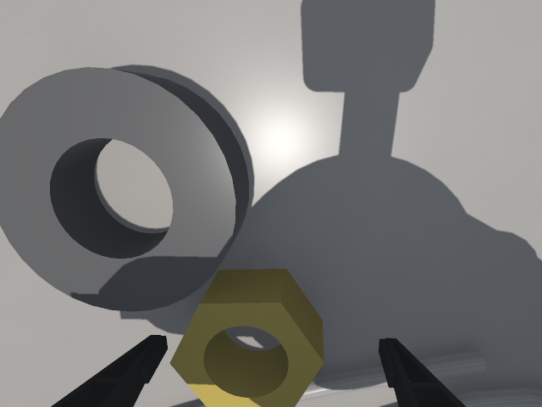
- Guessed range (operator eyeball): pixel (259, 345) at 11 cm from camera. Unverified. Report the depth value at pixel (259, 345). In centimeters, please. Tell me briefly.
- It's 12 cm away.
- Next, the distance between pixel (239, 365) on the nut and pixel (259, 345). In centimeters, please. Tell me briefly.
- Straight line: 1 cm.
